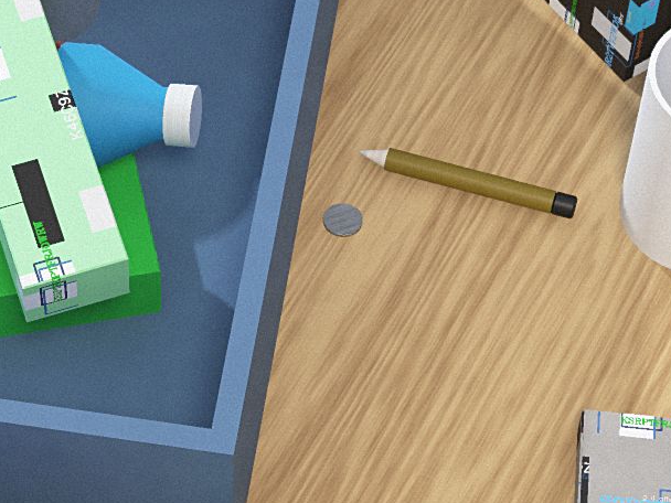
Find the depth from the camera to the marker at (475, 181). 1.35 m
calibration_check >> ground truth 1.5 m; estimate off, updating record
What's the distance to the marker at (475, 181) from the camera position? 1.5 m
